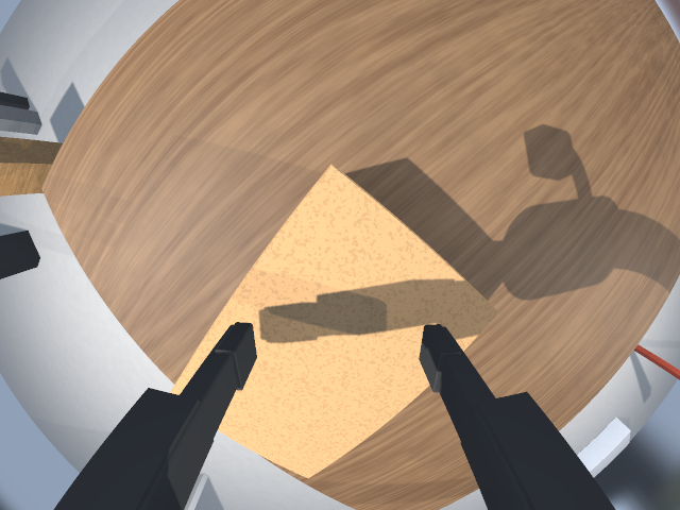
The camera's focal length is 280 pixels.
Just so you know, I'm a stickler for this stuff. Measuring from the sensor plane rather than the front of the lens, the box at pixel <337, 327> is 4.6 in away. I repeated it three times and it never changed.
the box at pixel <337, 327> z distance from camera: 4.6 in
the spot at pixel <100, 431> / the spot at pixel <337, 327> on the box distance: 90.9 in
